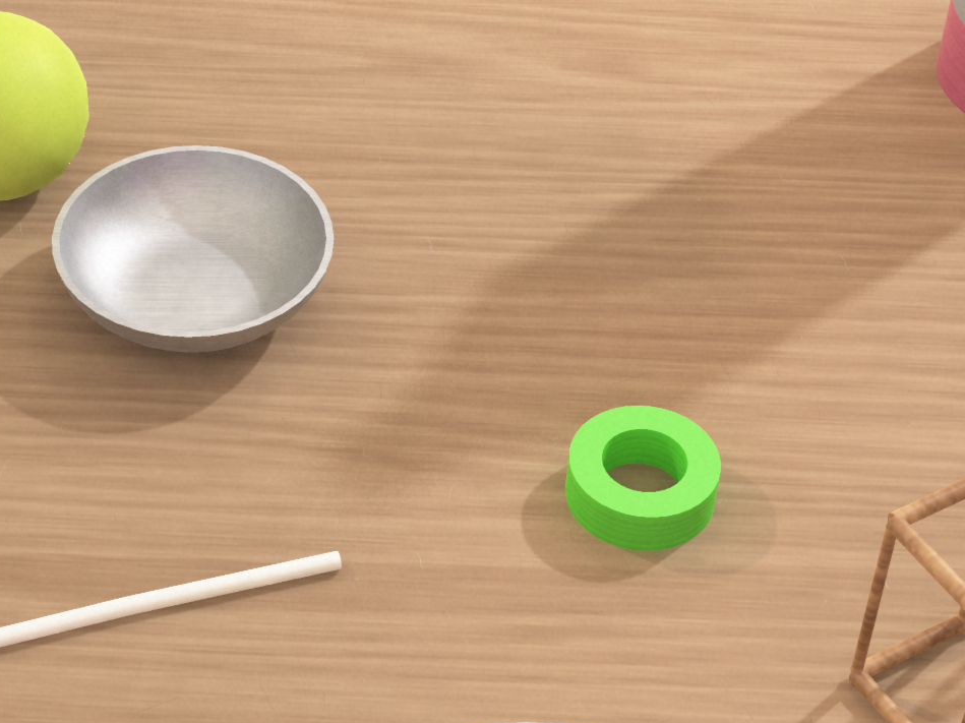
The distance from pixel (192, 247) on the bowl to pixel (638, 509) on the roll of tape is 23 cm.
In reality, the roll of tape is 6 cm wide.
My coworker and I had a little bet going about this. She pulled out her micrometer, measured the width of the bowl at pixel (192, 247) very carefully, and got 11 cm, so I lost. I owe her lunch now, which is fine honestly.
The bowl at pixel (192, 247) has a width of 11 cm.
